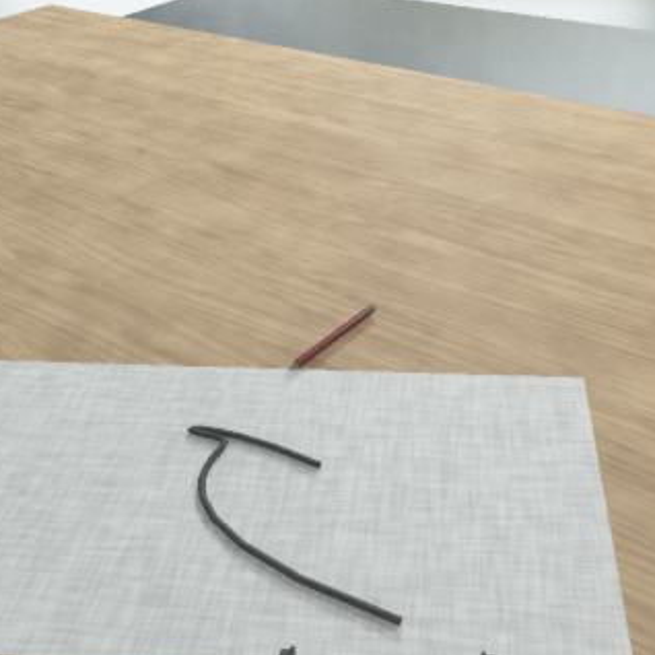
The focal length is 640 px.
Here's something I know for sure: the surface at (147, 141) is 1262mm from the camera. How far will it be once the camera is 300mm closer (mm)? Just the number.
962
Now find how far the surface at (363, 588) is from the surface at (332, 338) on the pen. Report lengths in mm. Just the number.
313
